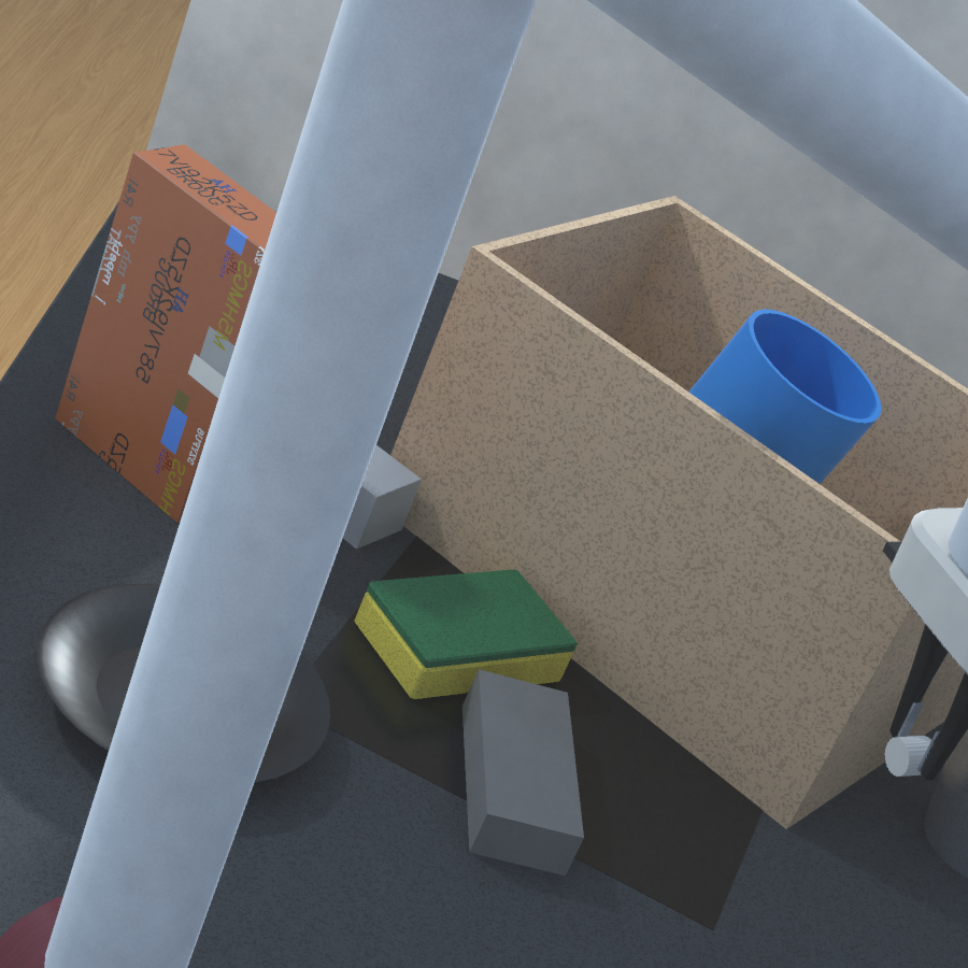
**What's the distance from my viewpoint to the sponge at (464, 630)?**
117 cm.

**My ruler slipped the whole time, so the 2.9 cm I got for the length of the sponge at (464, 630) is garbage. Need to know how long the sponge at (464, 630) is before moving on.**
10.5 cm.

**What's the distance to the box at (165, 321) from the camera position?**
118.5 cm.

